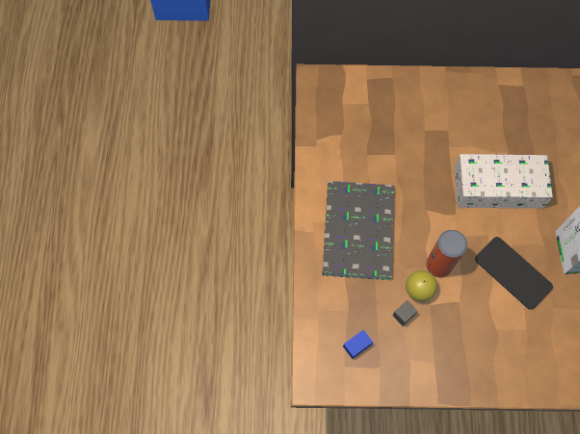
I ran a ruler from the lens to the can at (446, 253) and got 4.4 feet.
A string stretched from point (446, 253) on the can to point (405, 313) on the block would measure 0.5 feet.
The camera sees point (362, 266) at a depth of 4.8 feet.
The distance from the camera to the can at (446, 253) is 4.4 feet.
